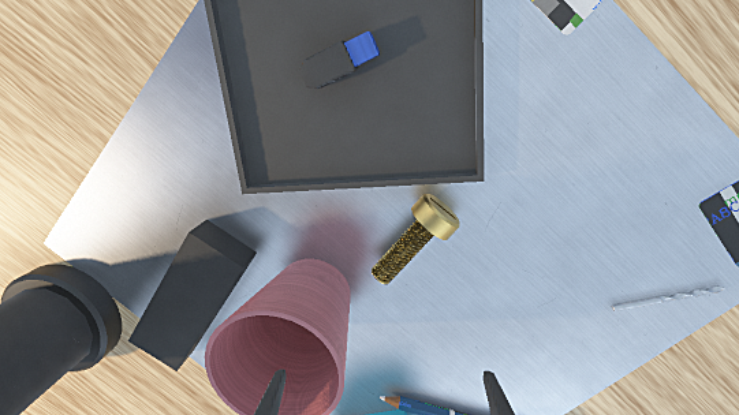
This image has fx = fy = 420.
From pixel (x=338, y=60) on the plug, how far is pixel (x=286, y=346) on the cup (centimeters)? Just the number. 19
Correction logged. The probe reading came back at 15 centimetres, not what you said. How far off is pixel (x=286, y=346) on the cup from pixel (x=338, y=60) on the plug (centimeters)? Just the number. 15
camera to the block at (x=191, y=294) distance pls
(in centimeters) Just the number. 23
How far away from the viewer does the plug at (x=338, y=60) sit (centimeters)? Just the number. 19
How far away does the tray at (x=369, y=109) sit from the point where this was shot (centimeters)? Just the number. 20
